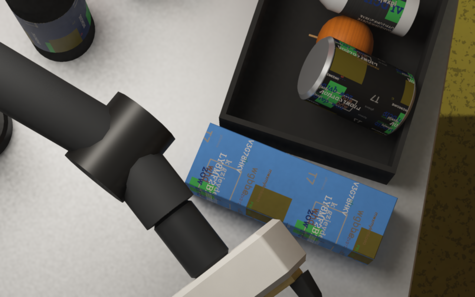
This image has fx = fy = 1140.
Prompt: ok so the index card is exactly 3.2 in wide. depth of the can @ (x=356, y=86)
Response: ~47 in

